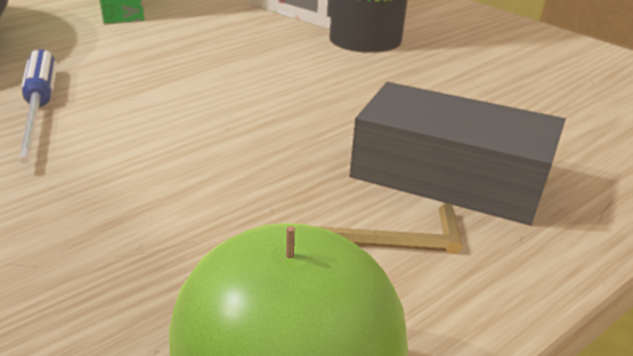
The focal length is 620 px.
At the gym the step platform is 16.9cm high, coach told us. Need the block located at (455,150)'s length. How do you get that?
Distance from the camera ≈ 31.4 cm
Edge pixels: (355, 120), (549, 172)
Size in the image = √((549 − 355)² + (172 − 120)²) = 201 px
Real size = distance from the camera × size in the image / focal length = 31.4 × 201 / 620 = 10.2 cm
